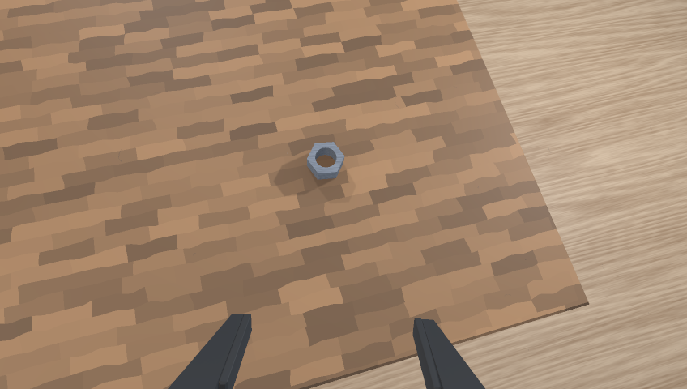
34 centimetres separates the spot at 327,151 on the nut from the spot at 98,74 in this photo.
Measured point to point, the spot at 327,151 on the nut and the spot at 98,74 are 34 centimetres apart.
